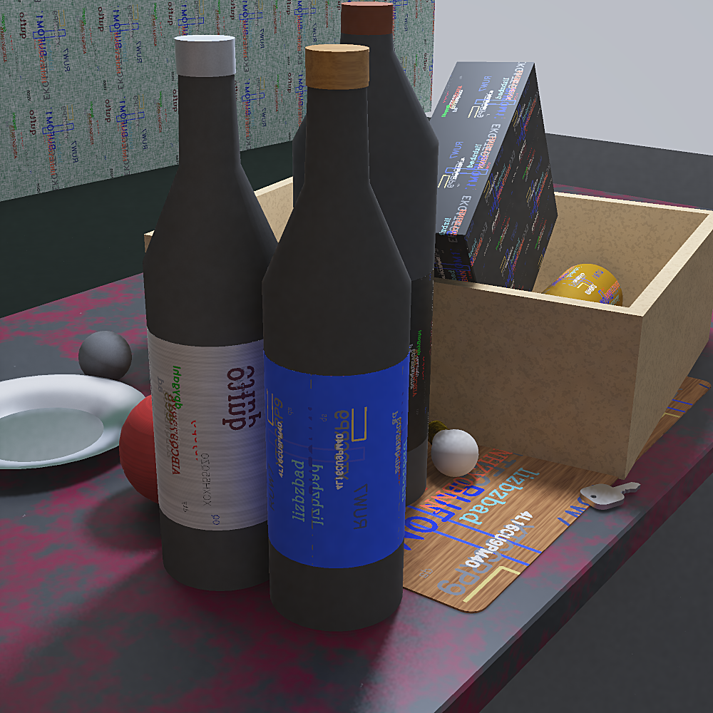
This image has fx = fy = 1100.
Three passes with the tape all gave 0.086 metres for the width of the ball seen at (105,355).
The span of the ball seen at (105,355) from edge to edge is 0.086 metres.
